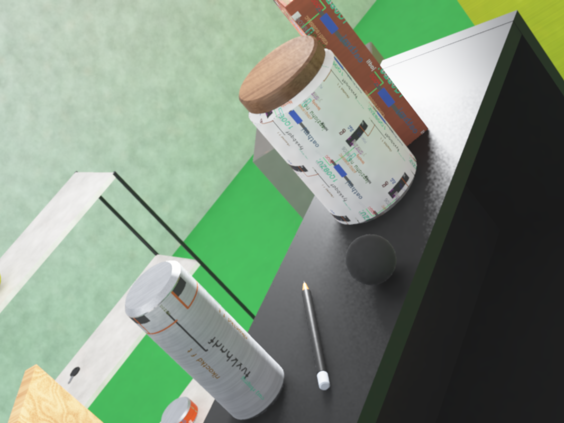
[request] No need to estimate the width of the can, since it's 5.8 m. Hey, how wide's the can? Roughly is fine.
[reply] That 5.8 m doesn't fit this picture. I'd estimate 0.05 m.
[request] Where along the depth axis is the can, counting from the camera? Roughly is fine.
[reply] 0.78 m.
